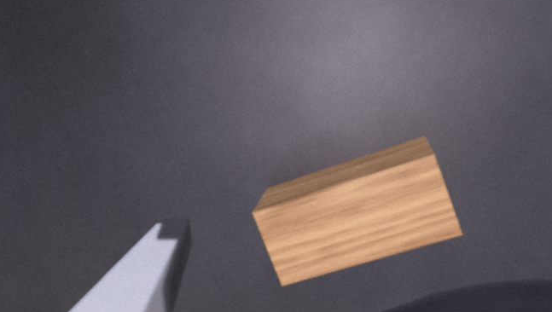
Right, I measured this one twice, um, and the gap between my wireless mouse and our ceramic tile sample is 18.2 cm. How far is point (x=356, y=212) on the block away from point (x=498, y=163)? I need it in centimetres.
Around 6.4 centimetres, point to point.
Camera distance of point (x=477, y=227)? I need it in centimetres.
Roughly 21.3 centimetres from the viewpoint.
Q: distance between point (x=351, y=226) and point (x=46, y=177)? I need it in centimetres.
14.3 centimetres or so.
